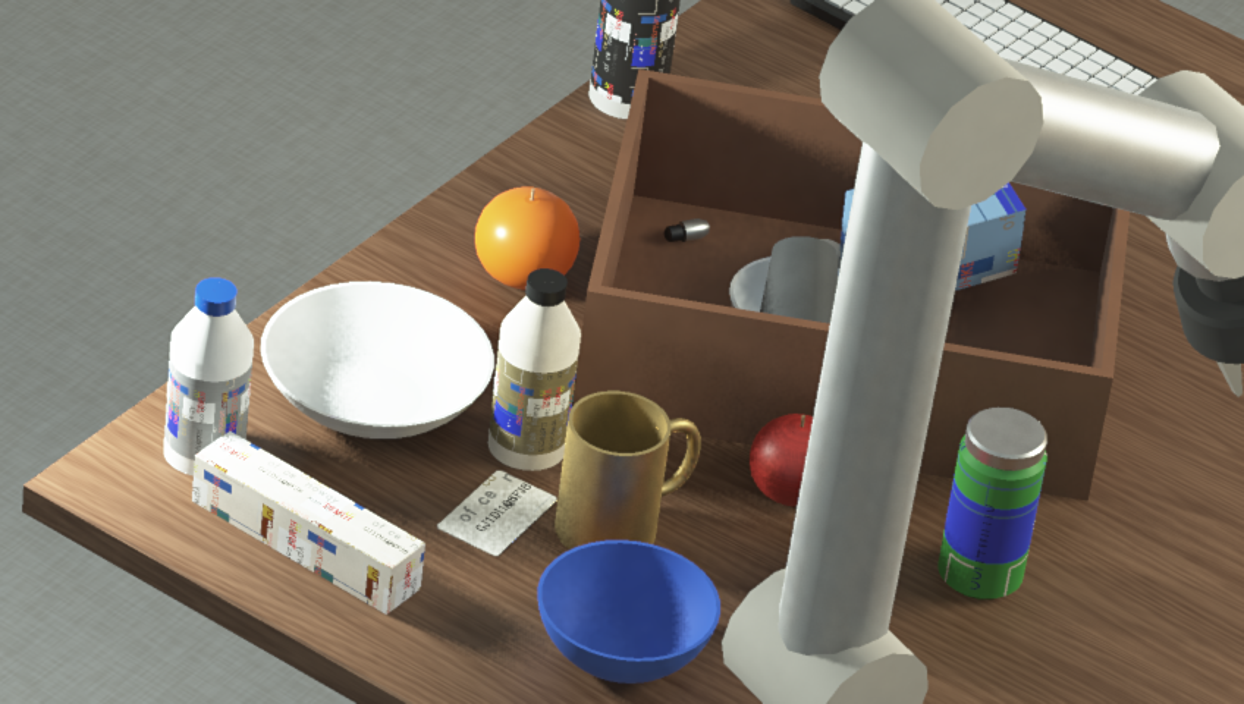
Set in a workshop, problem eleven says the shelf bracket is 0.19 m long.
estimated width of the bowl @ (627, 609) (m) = 0.13
